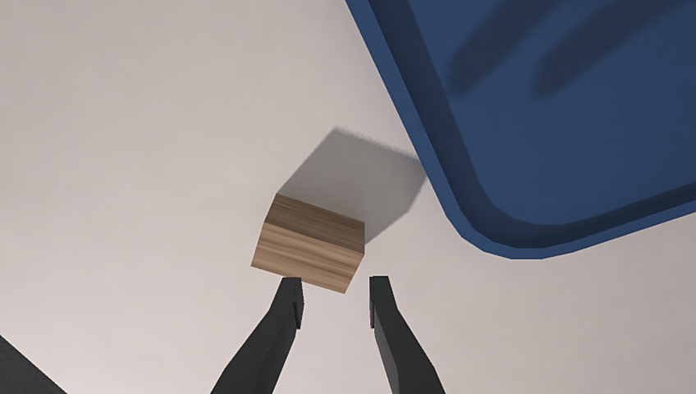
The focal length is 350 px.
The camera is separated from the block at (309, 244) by 177 mm.
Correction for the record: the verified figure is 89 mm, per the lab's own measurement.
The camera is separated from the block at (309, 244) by 89 mm.
